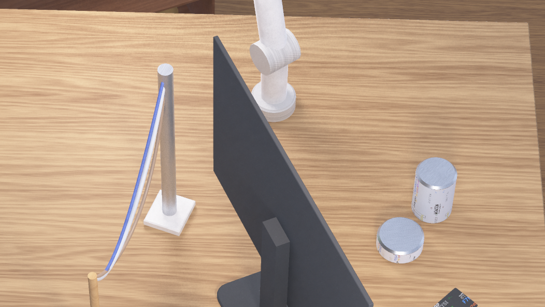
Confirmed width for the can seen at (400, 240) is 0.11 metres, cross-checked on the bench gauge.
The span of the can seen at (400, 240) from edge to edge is 0.11 metres.
